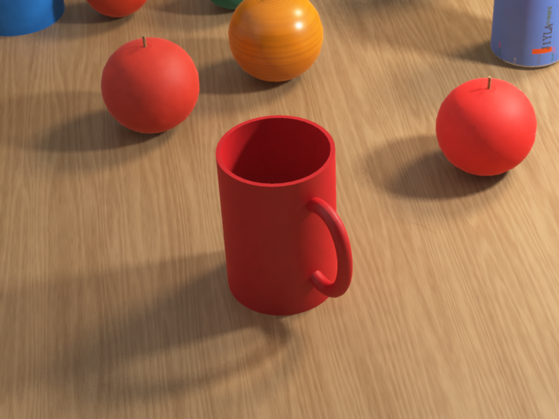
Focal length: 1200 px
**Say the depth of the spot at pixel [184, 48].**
Roughly 1087mm.

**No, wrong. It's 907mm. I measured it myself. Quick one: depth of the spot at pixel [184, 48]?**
907mm.

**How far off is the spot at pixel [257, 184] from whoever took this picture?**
Roughly 622mm.

